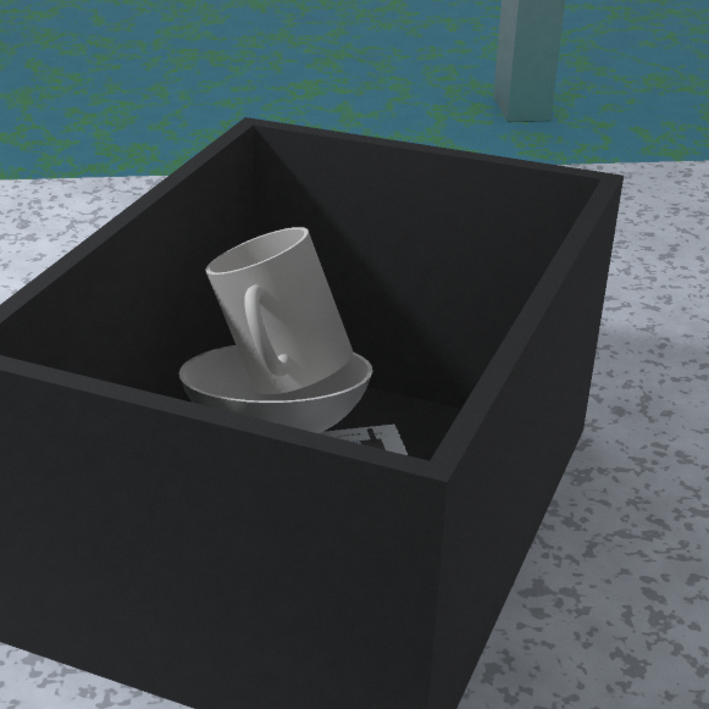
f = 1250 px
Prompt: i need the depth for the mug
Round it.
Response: 0.85 m

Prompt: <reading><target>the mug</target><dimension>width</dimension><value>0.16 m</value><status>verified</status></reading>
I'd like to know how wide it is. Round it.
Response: 0.16 m

